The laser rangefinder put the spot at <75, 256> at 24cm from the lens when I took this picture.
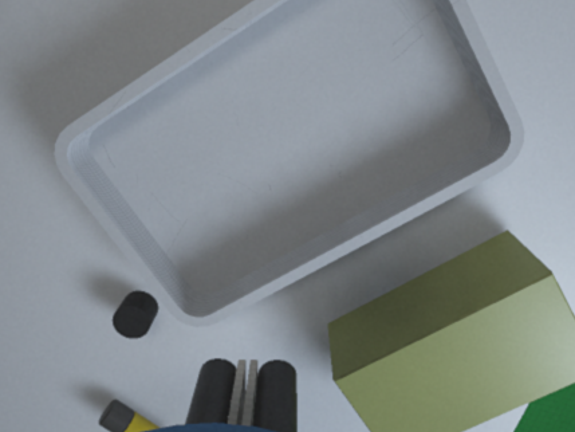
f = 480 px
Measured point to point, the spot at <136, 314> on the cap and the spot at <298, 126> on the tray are 11.8cm apart.
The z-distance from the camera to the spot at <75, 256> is 24cm.
